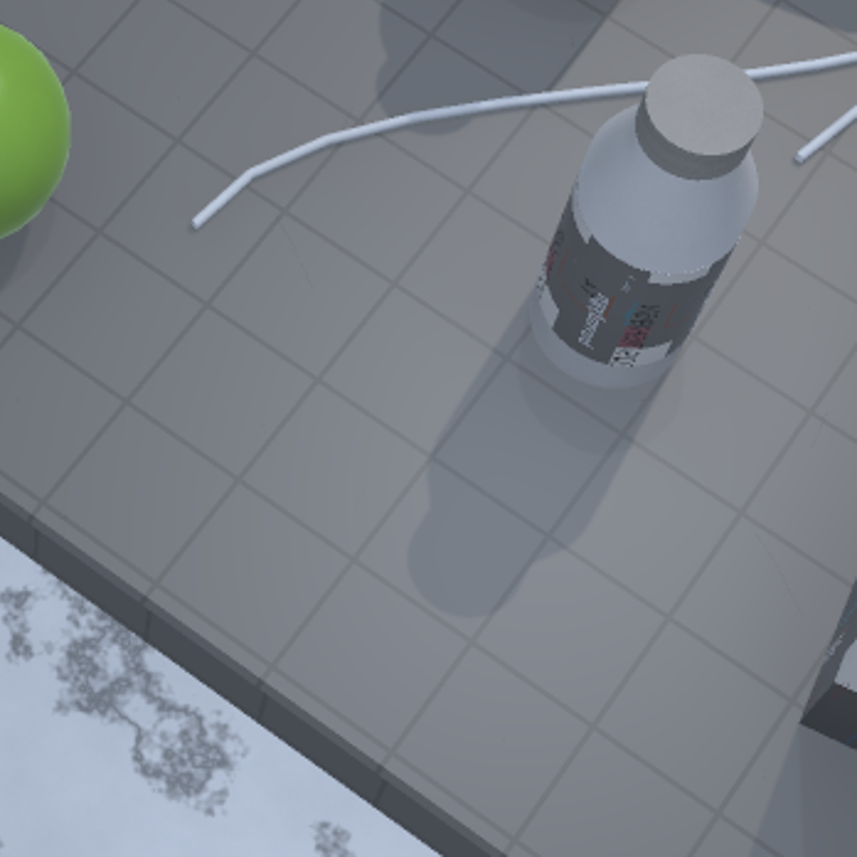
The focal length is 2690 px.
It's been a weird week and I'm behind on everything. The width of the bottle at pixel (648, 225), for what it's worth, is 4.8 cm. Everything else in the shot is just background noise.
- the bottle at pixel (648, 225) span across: 4.8 cm.
